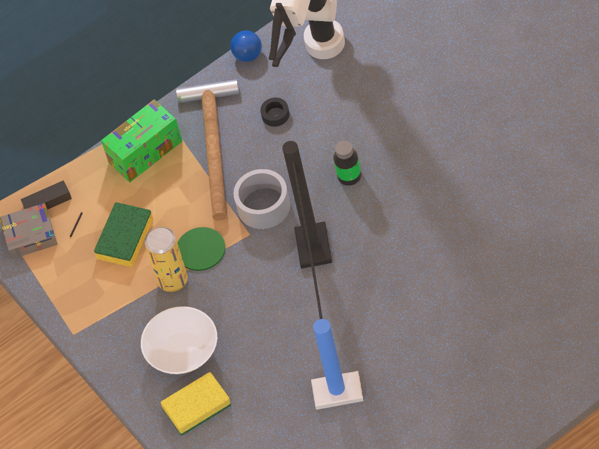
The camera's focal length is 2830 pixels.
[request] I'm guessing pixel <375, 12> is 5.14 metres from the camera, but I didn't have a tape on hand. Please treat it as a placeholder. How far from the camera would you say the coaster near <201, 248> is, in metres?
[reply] 4.91
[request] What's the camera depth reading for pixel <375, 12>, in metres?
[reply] 5.15
